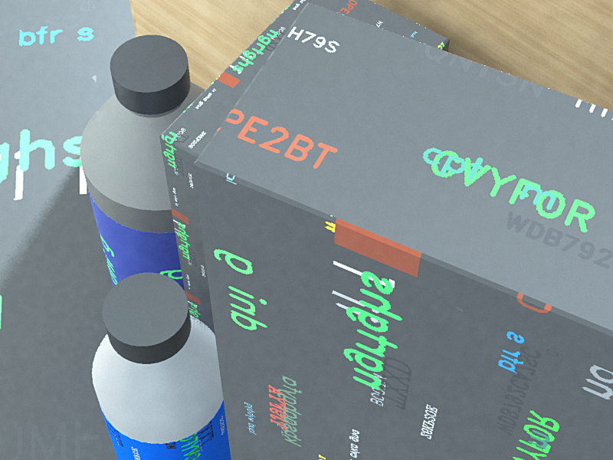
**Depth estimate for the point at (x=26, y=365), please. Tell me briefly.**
Around 21.5 in.

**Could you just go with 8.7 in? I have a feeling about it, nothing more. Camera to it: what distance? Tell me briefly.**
The point at (x=26, y=365) sits about 21.5 in away.

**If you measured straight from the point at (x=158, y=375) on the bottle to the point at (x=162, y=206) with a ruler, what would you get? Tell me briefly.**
Roughly 3.2 in in a straight line.

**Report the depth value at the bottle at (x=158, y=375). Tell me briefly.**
Looks like 16 in.

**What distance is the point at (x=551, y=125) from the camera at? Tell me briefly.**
10 in or so.

